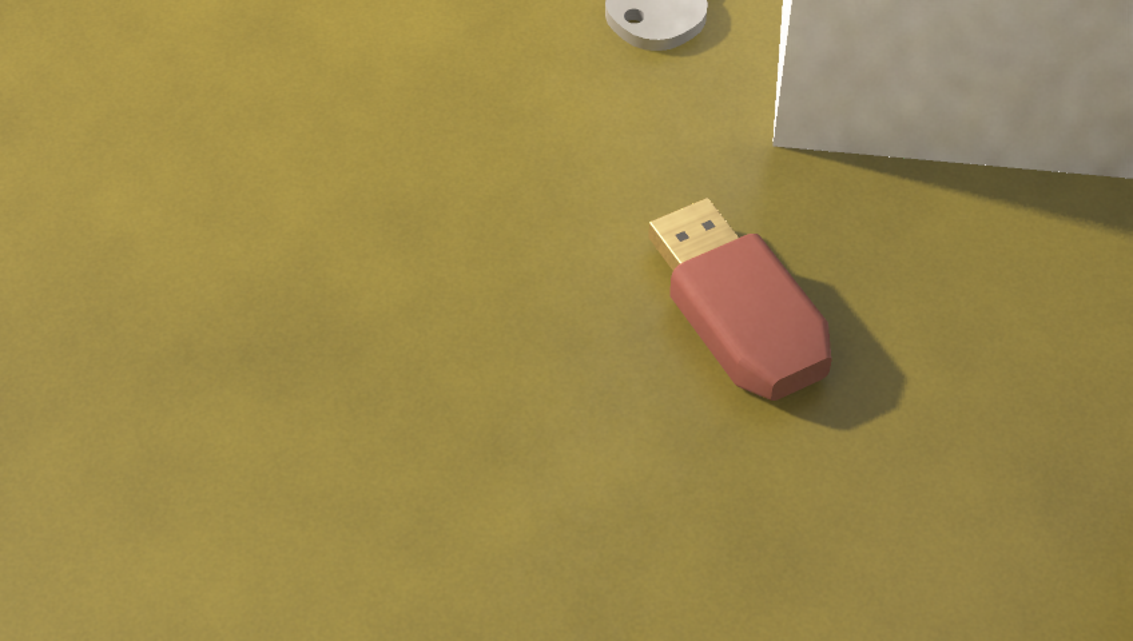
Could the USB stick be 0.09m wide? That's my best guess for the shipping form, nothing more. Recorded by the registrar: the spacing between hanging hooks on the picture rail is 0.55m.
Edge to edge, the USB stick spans 0.02m.
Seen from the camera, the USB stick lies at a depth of 0.35m.
